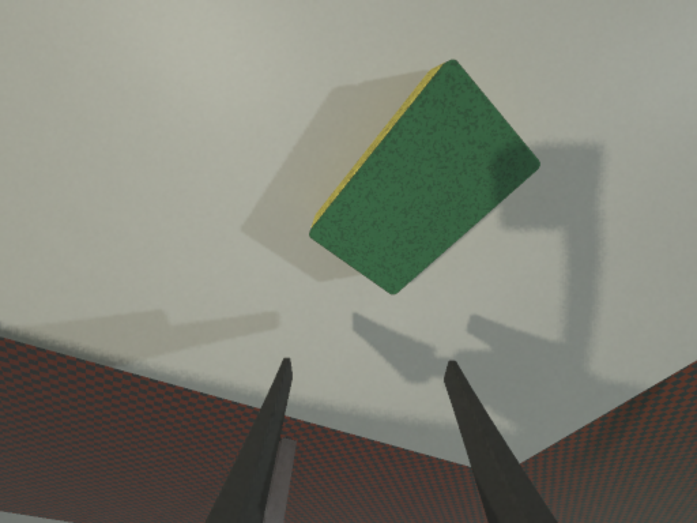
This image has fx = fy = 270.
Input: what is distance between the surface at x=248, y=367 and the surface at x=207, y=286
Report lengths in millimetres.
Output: 83mm.
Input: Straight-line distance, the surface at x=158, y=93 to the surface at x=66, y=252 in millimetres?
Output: 125mm.
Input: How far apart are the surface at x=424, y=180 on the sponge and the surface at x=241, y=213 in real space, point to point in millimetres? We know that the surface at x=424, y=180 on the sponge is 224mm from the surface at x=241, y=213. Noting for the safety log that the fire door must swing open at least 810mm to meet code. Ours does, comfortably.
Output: 224mm.
